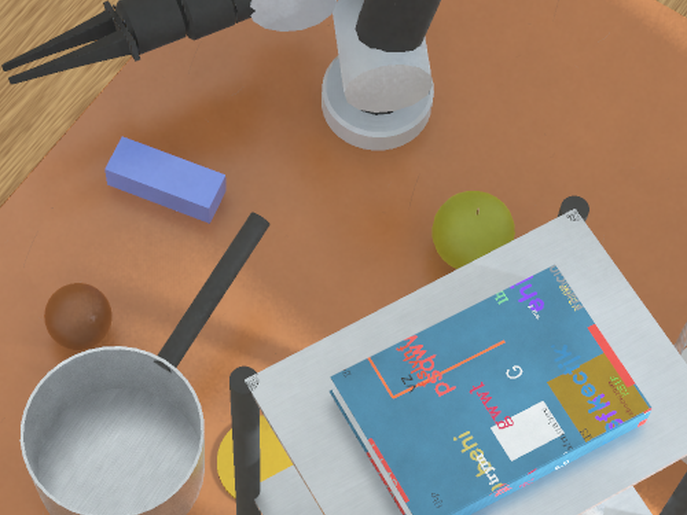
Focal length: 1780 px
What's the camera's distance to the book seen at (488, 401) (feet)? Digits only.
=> 4
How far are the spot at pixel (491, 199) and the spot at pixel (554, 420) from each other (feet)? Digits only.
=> 1.9
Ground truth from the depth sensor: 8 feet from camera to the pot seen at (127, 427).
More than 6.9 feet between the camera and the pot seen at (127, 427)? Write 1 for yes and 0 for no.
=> 1
